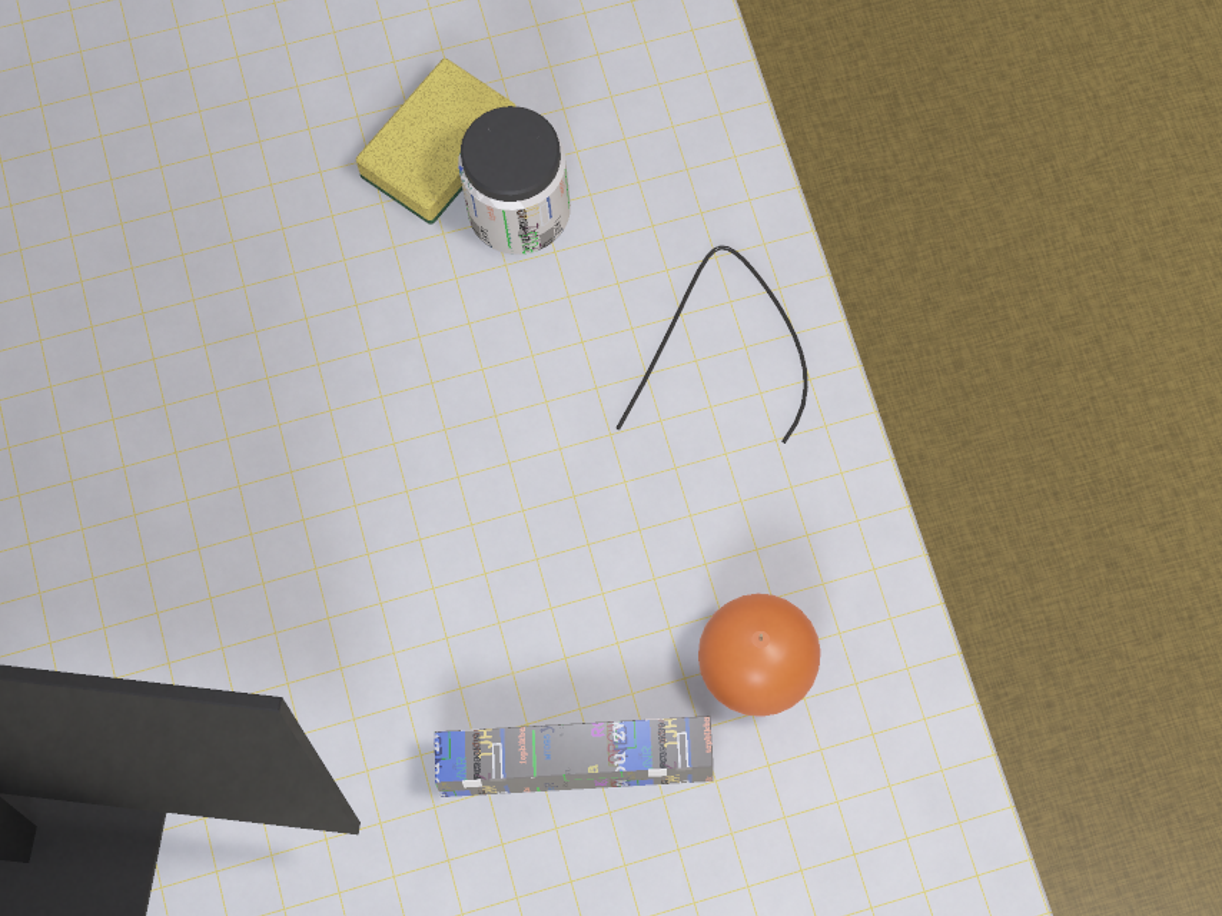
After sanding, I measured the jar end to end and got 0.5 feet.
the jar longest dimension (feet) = 0.5
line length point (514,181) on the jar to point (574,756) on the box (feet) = 1.8
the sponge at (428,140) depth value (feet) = 8.3
